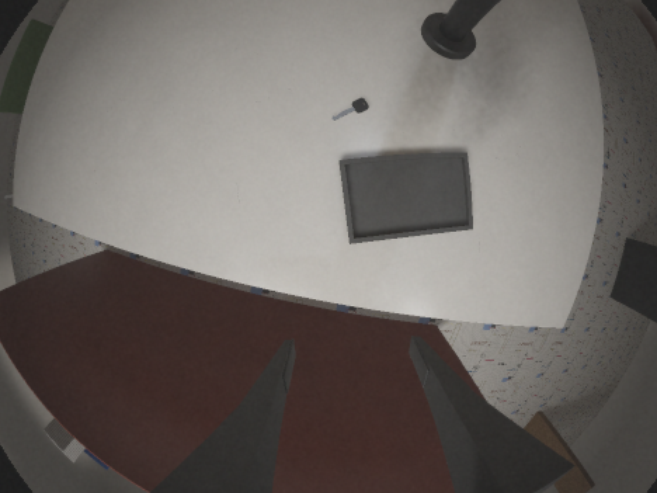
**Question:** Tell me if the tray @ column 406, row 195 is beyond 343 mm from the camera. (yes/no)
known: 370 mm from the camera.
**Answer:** Yes.

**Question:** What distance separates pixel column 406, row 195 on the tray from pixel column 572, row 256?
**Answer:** 470 mm.

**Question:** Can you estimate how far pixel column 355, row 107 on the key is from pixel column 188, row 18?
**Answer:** 456 mm.

